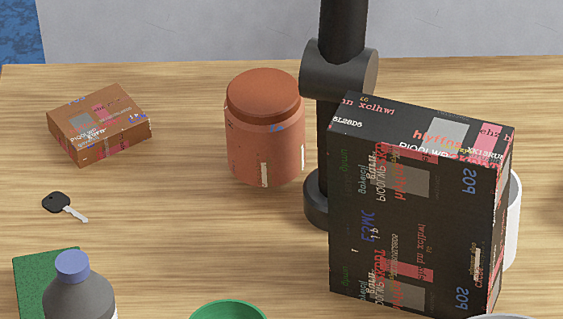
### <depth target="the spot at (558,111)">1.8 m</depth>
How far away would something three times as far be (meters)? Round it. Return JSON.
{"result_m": 5.4}

